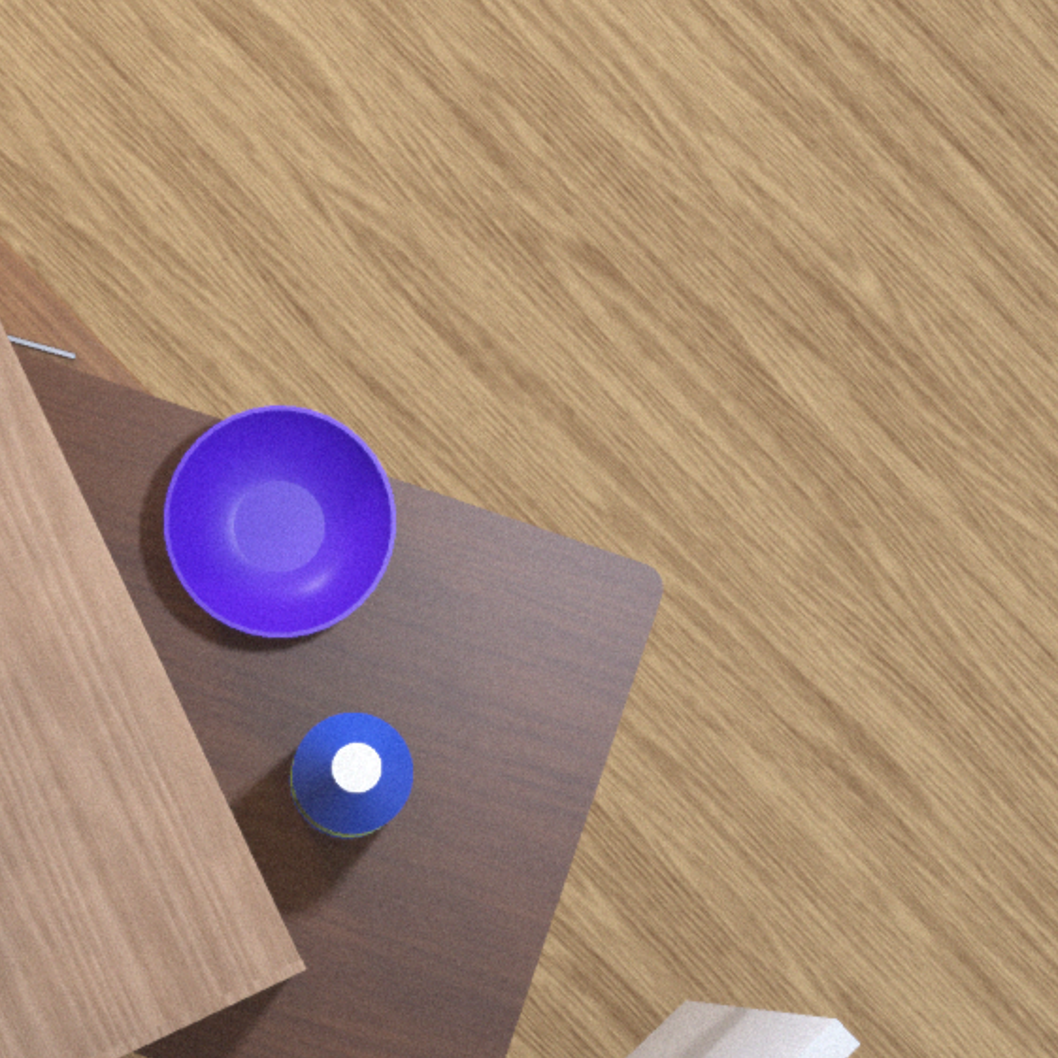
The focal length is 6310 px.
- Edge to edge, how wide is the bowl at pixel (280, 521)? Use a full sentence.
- The width of the bowl at pixel (280, 521) is 0.15 m.
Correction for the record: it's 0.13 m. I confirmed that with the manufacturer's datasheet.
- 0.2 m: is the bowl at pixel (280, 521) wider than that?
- no
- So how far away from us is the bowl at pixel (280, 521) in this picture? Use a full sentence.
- The camera is separated from the bowl at pixel (280, 521) by 3.6 m.
